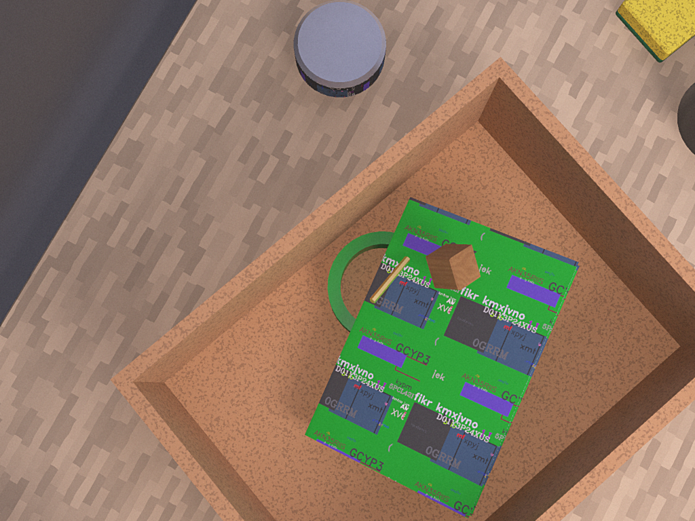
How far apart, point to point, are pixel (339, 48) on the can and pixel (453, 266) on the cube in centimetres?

~24.2 cm

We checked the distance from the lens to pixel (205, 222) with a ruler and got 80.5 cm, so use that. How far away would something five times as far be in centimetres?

402.5 cm

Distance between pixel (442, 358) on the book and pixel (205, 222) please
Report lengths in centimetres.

~25.4 cm

